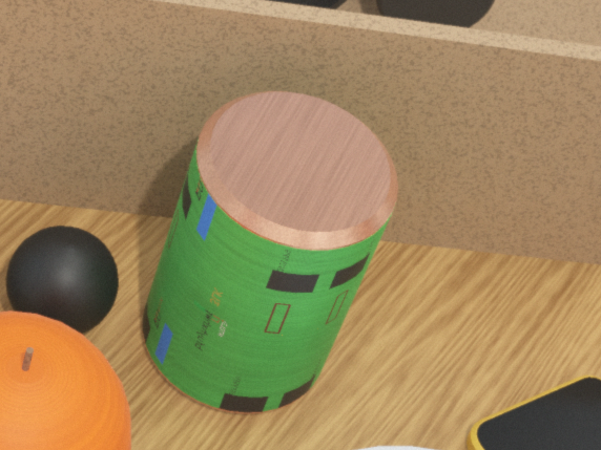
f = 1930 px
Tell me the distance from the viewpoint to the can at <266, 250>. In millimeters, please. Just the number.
667
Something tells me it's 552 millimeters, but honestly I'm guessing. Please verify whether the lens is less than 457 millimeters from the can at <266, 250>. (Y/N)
N
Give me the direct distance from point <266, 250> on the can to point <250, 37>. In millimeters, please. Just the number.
96
